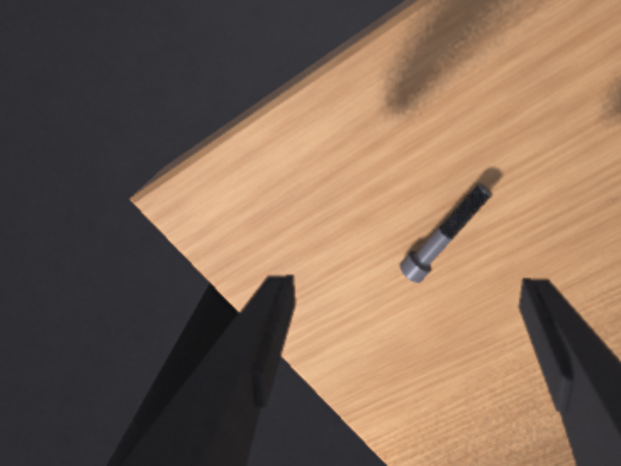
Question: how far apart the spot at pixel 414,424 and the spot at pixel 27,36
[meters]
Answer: 1.176m

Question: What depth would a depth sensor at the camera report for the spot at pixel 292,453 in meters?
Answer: 1.63m

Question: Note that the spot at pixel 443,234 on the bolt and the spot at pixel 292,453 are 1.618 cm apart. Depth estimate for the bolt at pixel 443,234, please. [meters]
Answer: 0.152m

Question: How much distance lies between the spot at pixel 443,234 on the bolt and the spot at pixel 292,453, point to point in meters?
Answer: 1.618 cm can't be right. It looks like about 1.618m.

